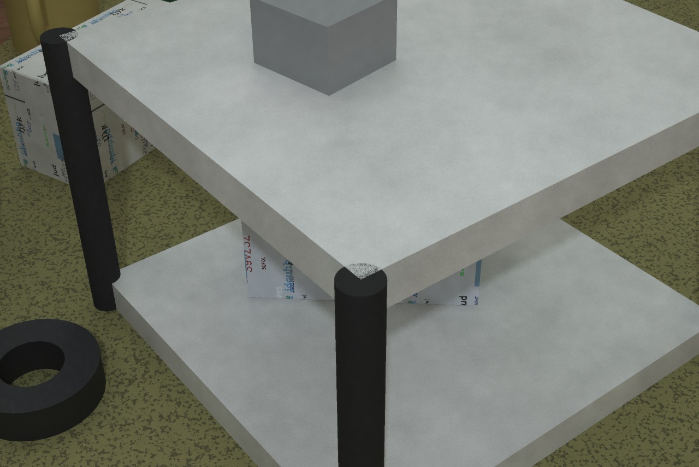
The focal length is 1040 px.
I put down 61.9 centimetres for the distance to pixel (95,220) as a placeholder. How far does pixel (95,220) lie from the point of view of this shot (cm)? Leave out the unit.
53
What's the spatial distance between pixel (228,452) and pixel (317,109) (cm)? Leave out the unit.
17
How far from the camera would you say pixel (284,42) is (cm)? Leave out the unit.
43.4
